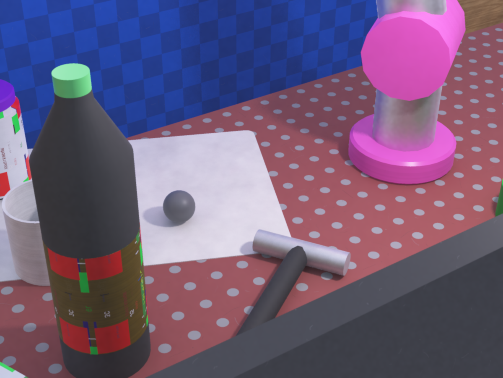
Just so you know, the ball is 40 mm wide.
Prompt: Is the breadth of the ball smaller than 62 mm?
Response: yes

